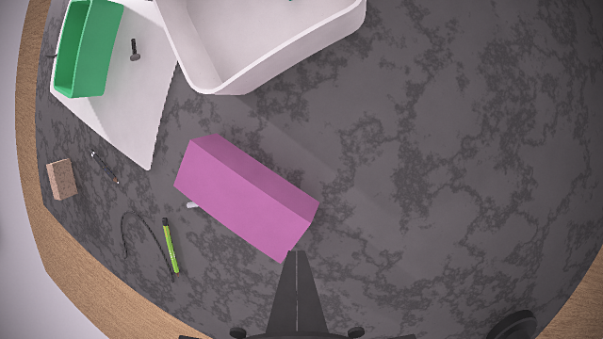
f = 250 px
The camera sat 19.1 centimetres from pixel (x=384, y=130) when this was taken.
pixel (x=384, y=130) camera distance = 19.1 centimetres
